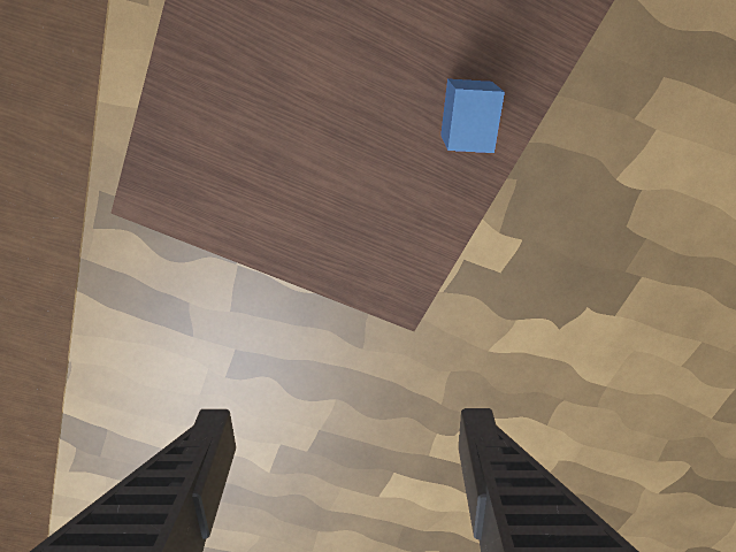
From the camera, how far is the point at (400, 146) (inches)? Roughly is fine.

16 inches.

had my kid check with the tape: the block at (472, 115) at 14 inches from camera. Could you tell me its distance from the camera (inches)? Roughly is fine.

14 inches.

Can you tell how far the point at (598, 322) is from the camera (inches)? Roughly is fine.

19 inches.

